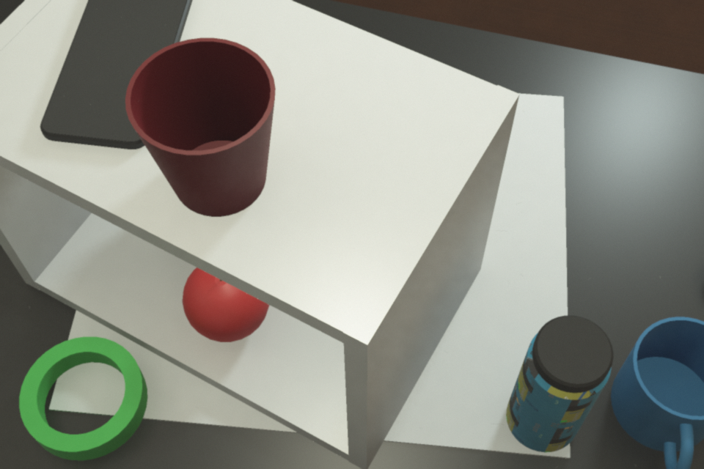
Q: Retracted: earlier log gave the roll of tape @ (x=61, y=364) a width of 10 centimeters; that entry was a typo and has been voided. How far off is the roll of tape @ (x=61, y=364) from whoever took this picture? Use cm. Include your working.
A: Real size: about 10.5 cm
Edges: (39, 442), (129, 352)
Size in pixels = sqrt((129 - 39)^2 + (442 - 352)^2) = 127 px
Focal length: about 950 px
Distance = focal length * real size / size in pixels = 950 * 10.5 / 127 = 78.5 cm
